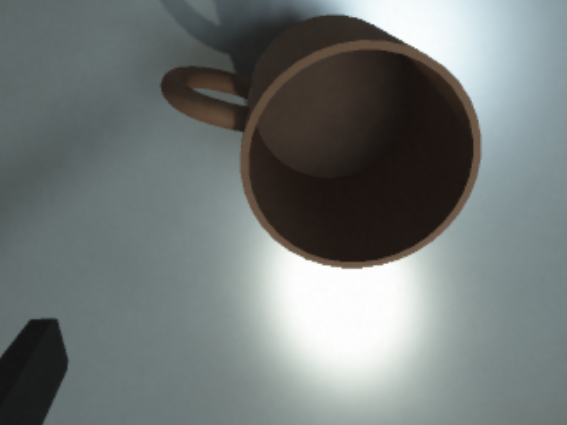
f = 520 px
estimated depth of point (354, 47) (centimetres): 17
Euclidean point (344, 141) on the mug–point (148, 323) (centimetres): 17
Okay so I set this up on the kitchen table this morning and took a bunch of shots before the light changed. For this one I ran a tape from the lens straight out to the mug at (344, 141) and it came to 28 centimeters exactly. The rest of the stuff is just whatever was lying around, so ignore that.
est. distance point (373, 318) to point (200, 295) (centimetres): 11
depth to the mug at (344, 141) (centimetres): 28
